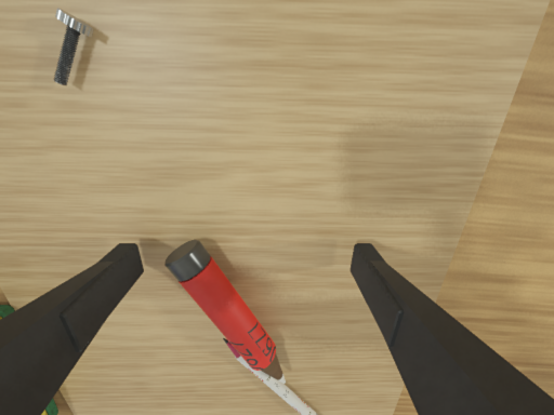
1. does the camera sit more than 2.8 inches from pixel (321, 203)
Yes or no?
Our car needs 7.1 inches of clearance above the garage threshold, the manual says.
yes
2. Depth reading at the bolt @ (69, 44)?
3.1 inches
